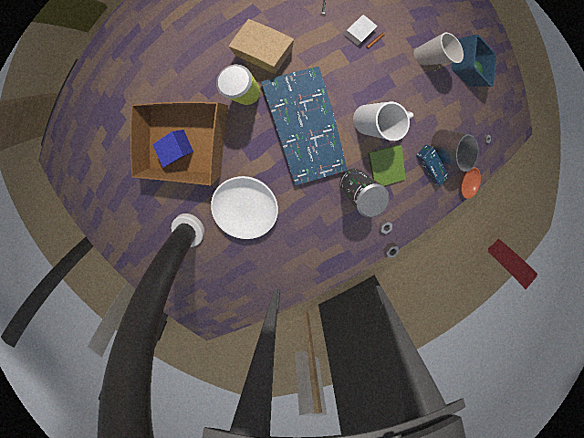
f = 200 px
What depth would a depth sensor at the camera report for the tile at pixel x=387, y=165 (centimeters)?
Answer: Relative to the camera, the tile at pixel x=387, y=165 sits at a depth of 42.5 centimetres.
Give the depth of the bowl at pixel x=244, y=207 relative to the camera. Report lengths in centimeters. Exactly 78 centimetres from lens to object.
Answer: The bowl at pixel x=244, y=207 sits 78 centimetres from the camera.
